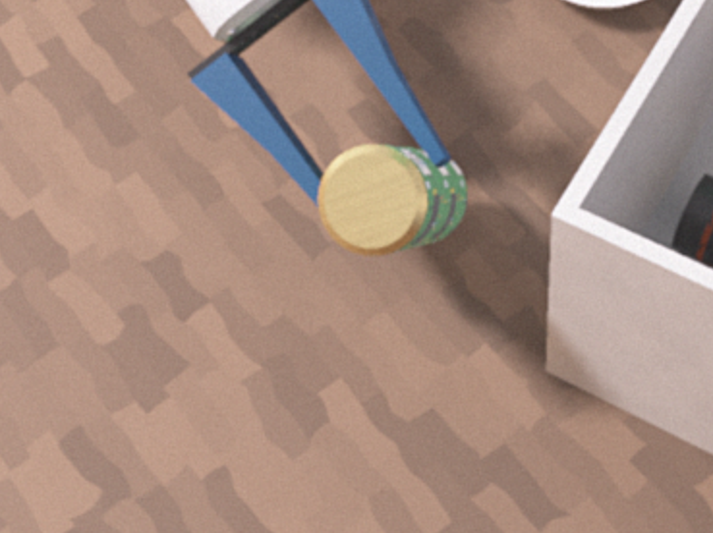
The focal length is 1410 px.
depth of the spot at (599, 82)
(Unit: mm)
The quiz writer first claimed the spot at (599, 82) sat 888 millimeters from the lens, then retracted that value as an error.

860 millimeters.

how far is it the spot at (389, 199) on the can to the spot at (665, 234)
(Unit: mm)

212 millimeters.

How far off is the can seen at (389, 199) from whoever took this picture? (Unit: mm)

665 millimeters.

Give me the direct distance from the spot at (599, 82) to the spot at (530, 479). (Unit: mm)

260 millimeters.

